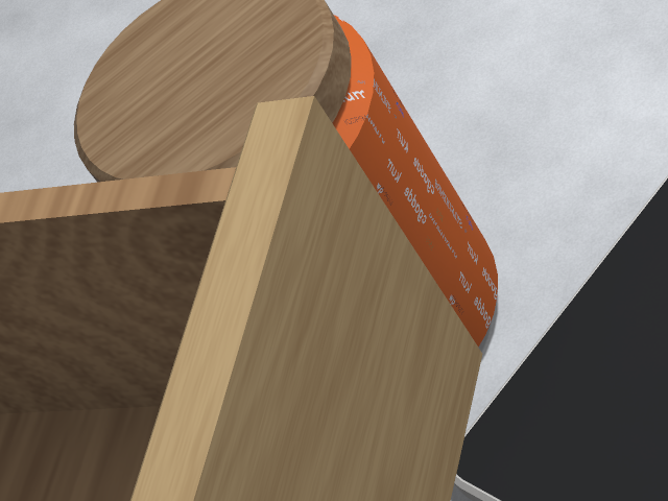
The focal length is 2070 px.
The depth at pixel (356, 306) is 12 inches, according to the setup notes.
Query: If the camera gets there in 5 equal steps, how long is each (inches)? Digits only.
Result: 2.4
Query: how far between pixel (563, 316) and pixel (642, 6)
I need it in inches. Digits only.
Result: 3.9
